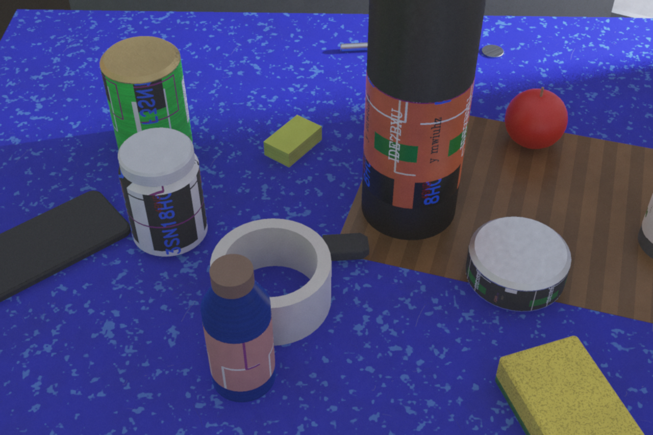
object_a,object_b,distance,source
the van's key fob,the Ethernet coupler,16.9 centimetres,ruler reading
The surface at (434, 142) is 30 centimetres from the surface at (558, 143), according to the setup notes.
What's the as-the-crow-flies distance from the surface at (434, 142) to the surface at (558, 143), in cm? 30 centimeters
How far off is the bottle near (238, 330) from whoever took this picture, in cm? approximately 78.5 centimeters
